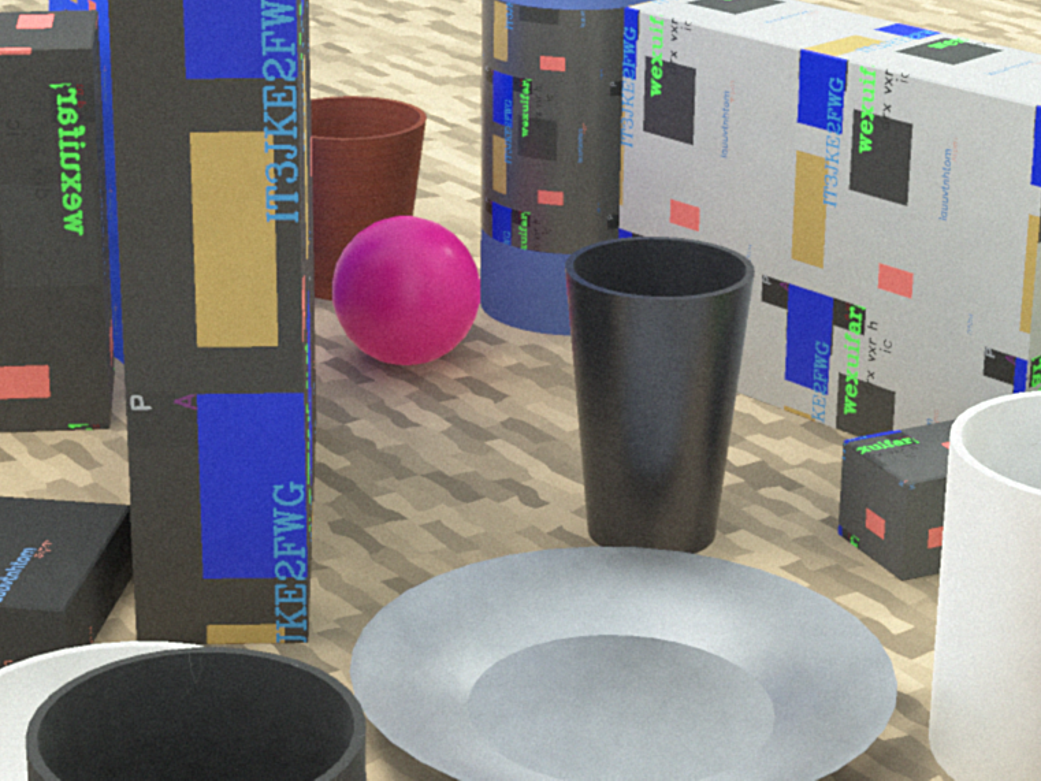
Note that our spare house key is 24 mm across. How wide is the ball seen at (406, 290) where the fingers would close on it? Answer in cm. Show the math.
Distance ≈ 111.5 cm
Opposite edges: (333, 290), (479, 290)
Span in pixels = 479 − 333 = 146 px
Focal length ≈ 2520 px
True span = distance × span in pixels ÷ focal length = 111.5 × 146 ÷ 2520 = 6.5 cm
